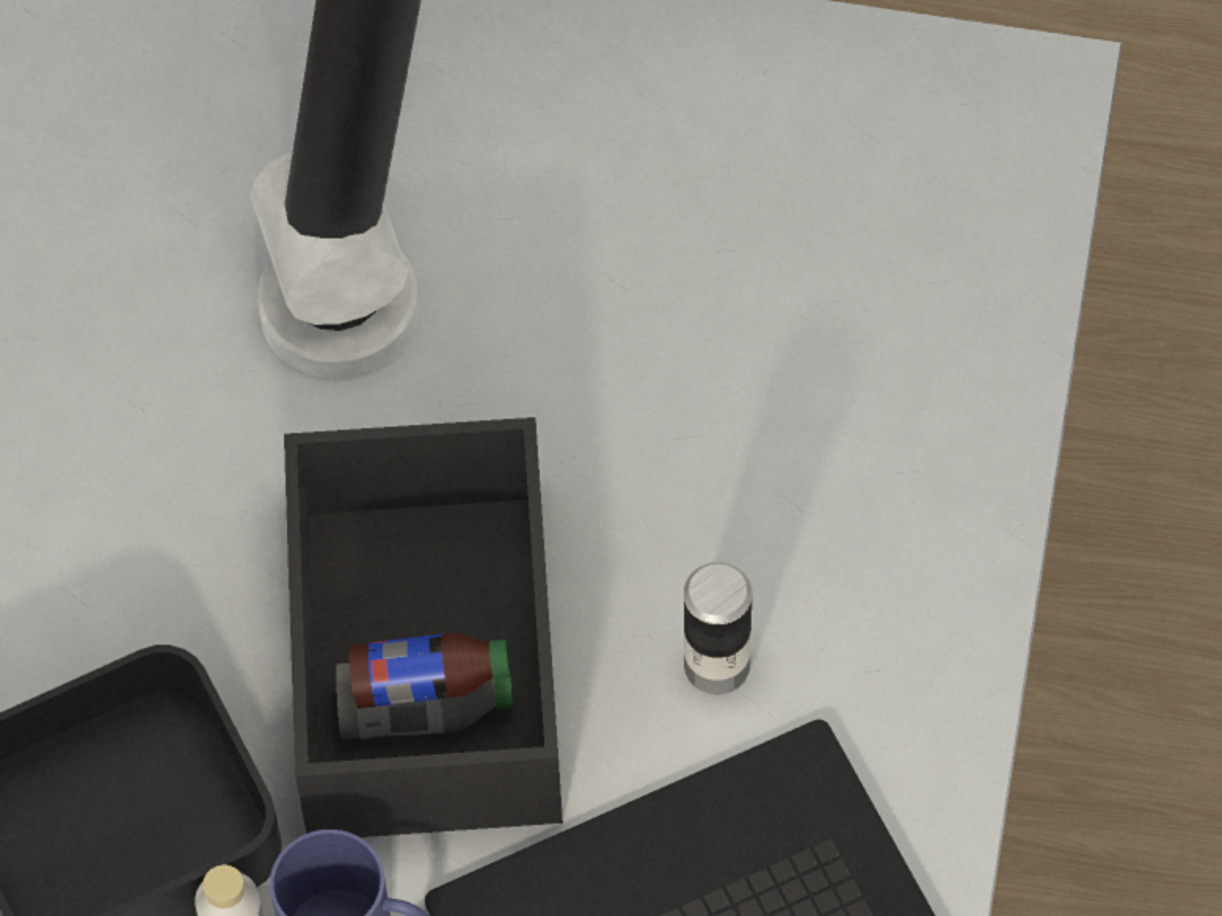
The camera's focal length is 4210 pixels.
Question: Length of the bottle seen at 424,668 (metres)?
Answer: 0.12 m

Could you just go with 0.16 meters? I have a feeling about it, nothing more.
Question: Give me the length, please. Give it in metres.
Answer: 0.12 m

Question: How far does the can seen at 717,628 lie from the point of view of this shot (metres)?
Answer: 3.25 m

